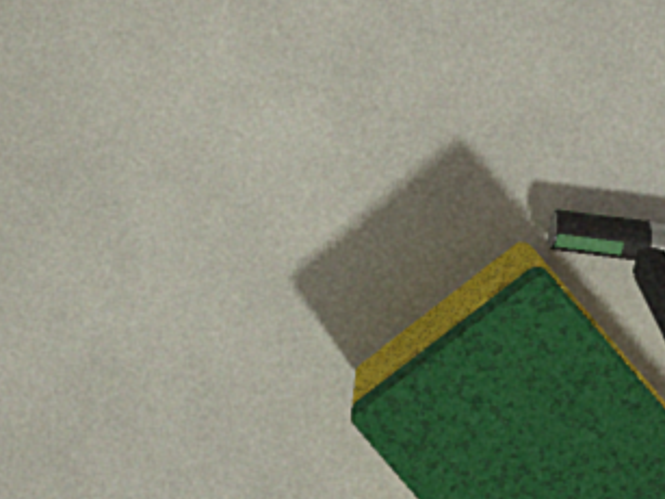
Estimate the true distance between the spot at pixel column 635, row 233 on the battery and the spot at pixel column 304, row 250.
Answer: Roughly 84 millimeters.
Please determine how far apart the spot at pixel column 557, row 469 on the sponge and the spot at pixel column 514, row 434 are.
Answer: Roughly 13 millimeters.
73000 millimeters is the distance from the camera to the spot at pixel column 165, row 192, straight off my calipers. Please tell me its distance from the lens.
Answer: 73000 millimeters can't be right. It looks like about 231 millimeters.
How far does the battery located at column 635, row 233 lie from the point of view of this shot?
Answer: Roughly 215 millimeters.
